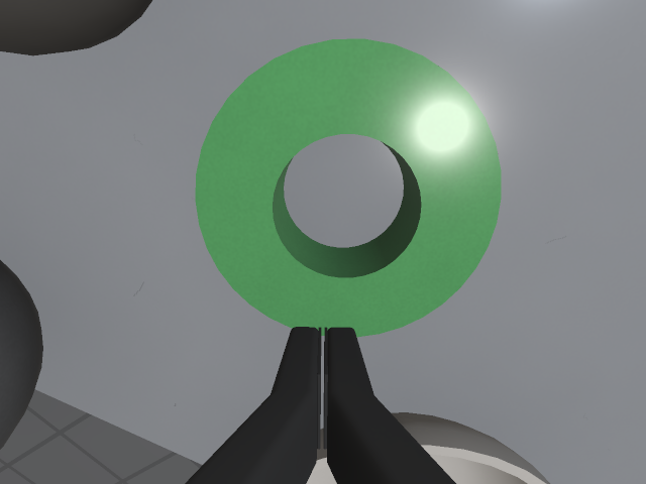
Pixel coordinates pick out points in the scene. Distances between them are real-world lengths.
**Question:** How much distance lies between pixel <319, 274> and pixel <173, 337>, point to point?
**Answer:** Roughly 6.1 cm in a straight line.

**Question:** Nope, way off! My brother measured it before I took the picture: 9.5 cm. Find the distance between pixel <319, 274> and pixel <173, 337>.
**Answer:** I get 9.5 cm.

